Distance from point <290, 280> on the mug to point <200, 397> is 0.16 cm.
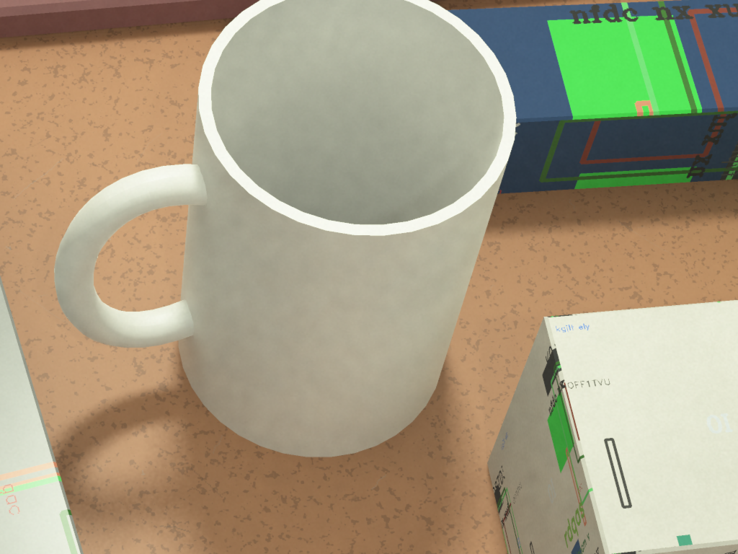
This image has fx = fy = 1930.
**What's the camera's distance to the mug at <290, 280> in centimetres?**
around 47 cm

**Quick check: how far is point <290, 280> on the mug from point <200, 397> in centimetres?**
I think there's been a mix-up: it looks like 9 cm, not 0.16 cm.

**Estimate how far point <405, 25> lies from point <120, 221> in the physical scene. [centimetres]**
around 9 cm

